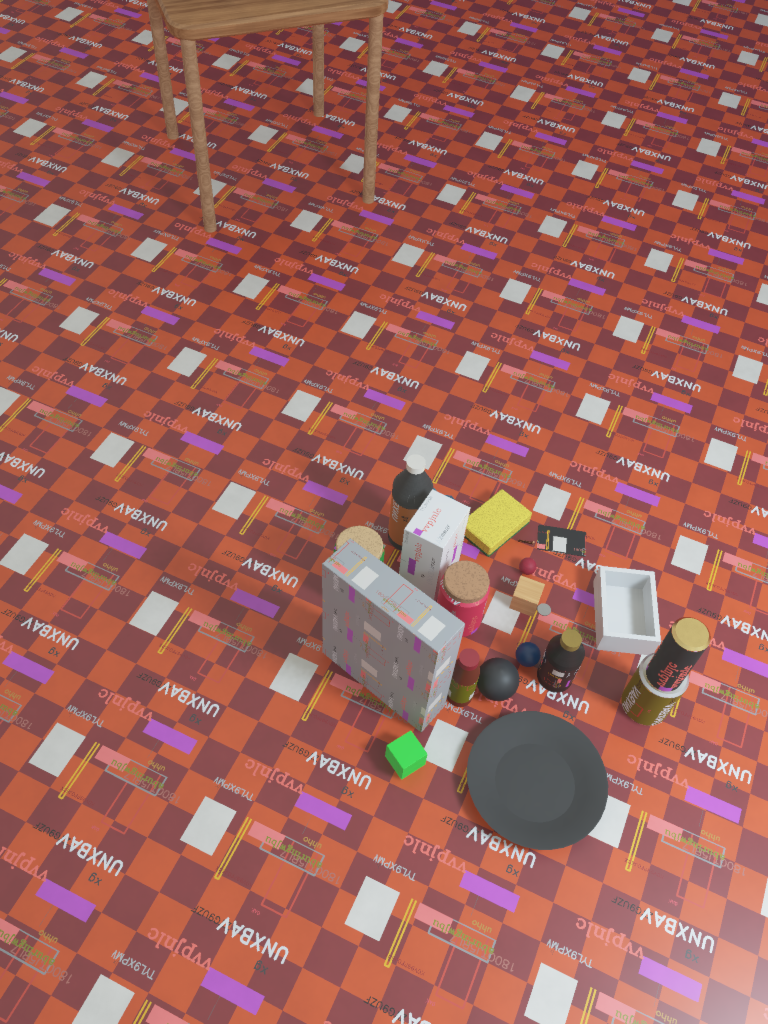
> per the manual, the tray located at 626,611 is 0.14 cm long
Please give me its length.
It looks closer to 0.14 m, so I'd double-check that 0.14 cm.
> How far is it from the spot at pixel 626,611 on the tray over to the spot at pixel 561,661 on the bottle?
0.22 m
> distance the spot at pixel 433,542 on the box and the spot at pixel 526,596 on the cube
0.21 m
